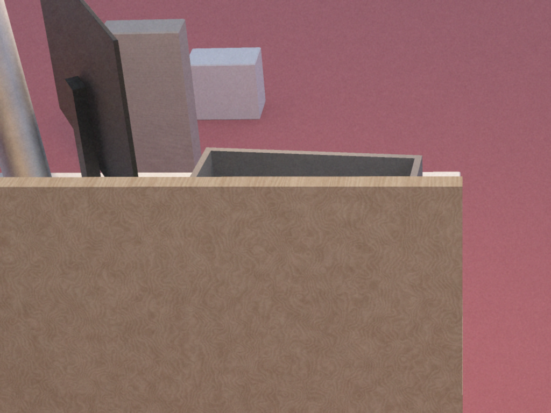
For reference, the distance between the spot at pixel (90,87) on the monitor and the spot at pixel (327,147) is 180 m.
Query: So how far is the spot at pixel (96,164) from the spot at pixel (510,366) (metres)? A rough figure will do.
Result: 1.2 m
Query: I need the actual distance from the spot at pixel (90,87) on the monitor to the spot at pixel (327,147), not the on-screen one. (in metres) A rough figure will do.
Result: Roughly 1.9 m. The 180 m figure must have the wrong number or unit.
